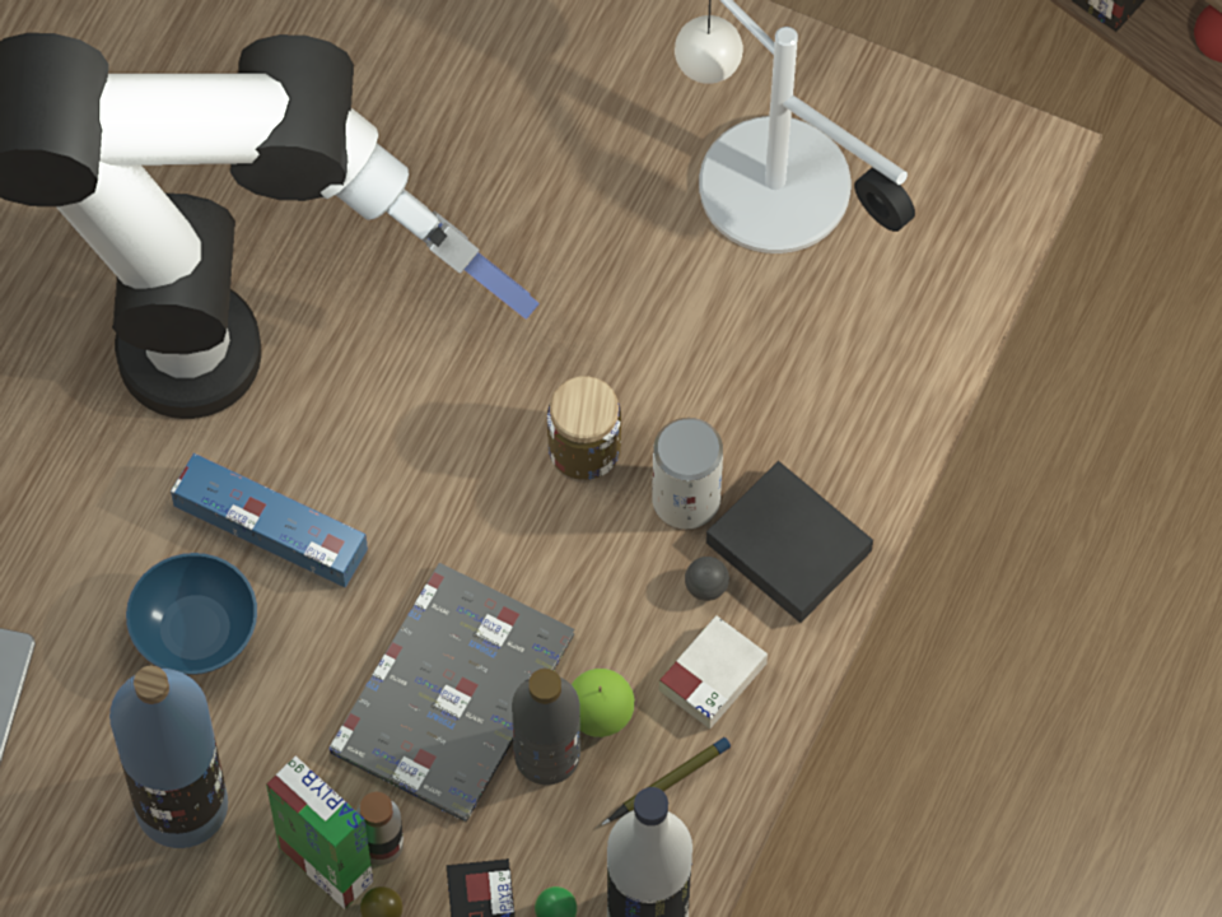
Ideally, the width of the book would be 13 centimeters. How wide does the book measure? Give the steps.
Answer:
Depth ≈ 414.3 cm
Endpoints: (386, 653), (512, 725)
Span in pixels = √((512 − 386)² + (725 − 653)²) = 145 px
Focal length ≈ 4360 px
Actual span = depth × span in pixels ÷ focal length = 414.3 × 145 ÷ 4360 = 13.8 cm
